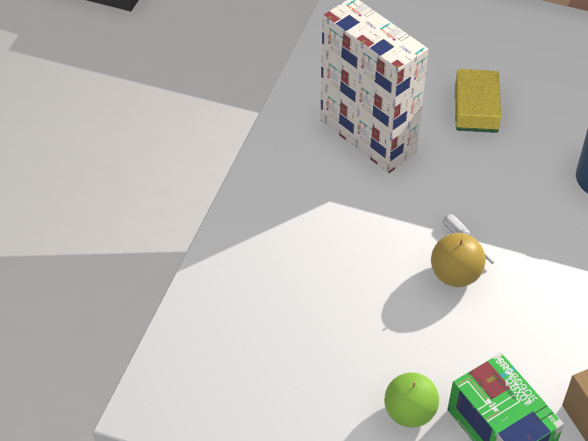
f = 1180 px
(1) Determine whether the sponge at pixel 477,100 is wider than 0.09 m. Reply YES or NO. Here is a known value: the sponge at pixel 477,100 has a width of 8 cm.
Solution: NO.
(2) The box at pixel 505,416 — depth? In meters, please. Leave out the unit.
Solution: 1.69
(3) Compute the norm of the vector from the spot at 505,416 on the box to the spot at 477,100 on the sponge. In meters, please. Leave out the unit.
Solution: 0.67
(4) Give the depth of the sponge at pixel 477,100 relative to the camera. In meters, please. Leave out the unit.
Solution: 2.14
